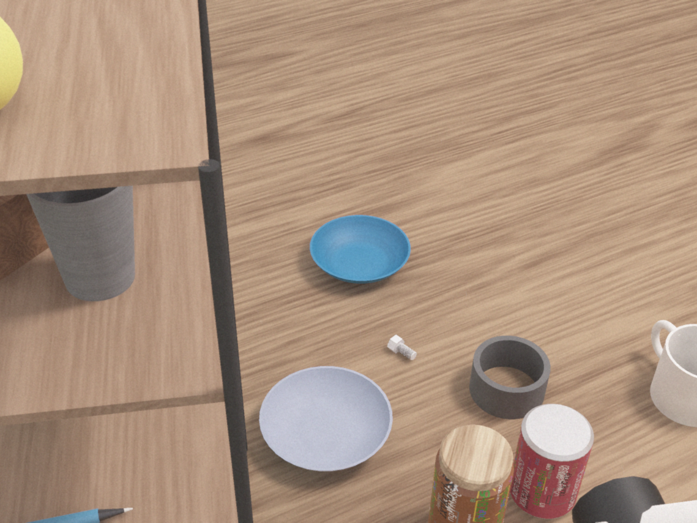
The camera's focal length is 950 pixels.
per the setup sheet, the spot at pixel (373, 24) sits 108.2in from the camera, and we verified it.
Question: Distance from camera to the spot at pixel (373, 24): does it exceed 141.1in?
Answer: Nope.

